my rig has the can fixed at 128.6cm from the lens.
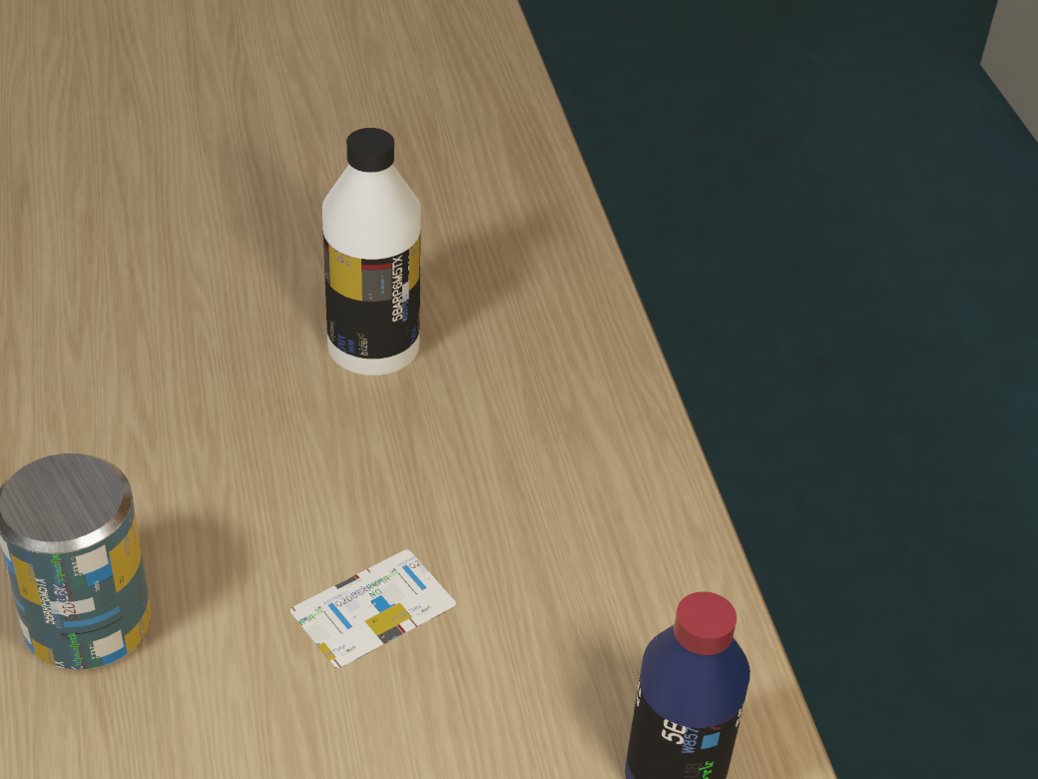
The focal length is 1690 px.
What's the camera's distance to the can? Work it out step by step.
Distance ≈ 128.6 cm (given)
Answer: 128.6 cm
